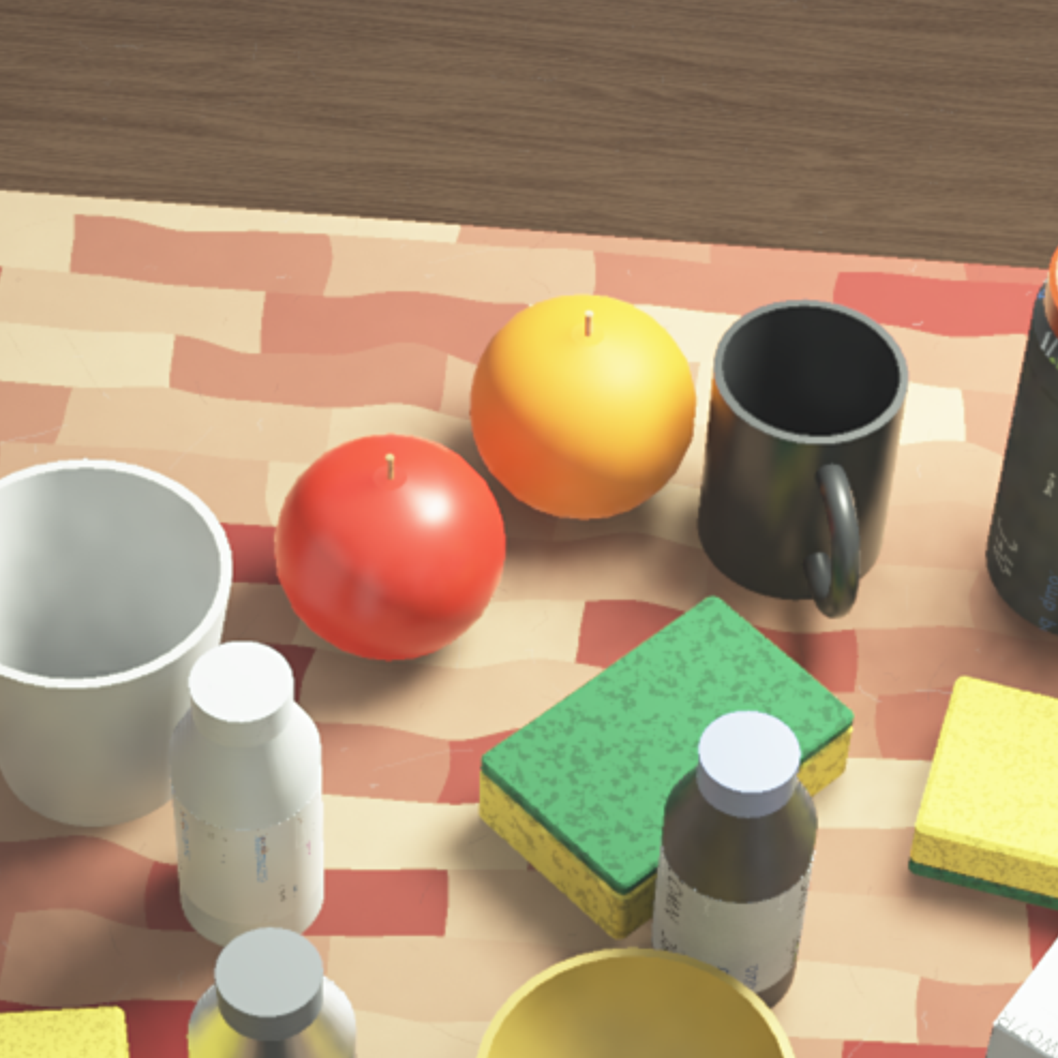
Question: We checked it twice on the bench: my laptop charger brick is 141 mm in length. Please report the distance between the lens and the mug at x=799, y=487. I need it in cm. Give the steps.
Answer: Physical size ≈ 10.4 cm
Edge pixels: (775, 596), (822, 300)
Size in the image = √((822 − 775)² + (596 − 300)²) = 300 px
Focal length ≈ 3590 px
Depth = focal length × physical size ÷ size in the image = 3590 × 10.4 ÷ 300 = 124.5 cm
